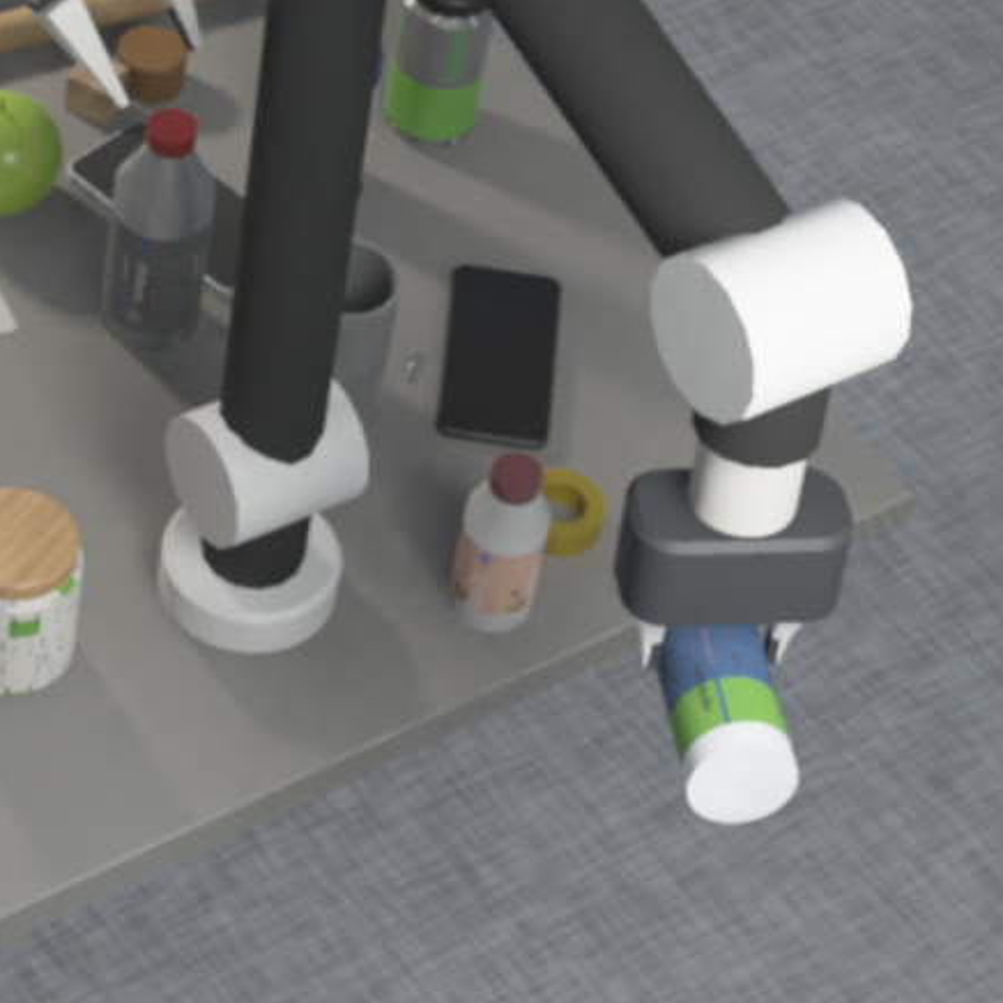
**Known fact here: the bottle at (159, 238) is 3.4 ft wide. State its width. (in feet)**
About 0.2 ft, going by the photo. Is 3.4 ft a typo?

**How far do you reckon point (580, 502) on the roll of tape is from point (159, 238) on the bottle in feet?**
1 ft.

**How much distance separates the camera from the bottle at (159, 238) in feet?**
8.4 ft.

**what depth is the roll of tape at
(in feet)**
8.5 ft.

